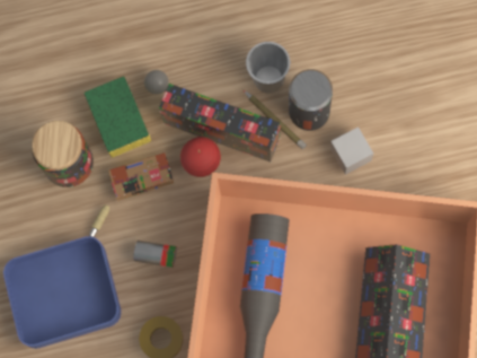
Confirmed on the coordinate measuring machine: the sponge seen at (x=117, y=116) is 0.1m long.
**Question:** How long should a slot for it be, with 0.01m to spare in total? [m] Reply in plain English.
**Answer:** It works out to 0.11m.

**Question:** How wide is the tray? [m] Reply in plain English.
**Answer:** The tray measures 0.14m across.

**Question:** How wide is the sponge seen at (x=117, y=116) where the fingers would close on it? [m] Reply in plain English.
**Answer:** The true width of the sponge seen at (x=117, y=116) is 0.06m.

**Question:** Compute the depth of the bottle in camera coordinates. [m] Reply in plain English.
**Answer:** The camera is separated from the bottle by 1.64m.

